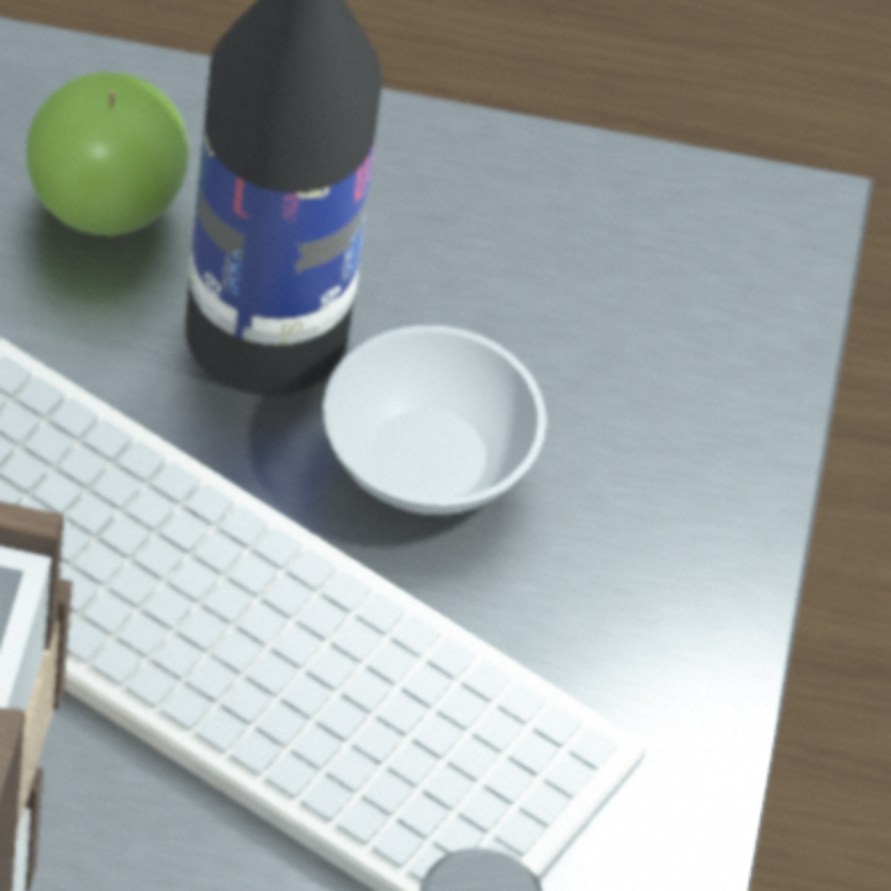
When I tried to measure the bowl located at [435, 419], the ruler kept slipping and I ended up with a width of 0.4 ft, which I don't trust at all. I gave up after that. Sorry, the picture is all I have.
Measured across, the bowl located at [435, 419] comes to 0.3 ft.
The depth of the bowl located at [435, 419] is 10.1 ft.
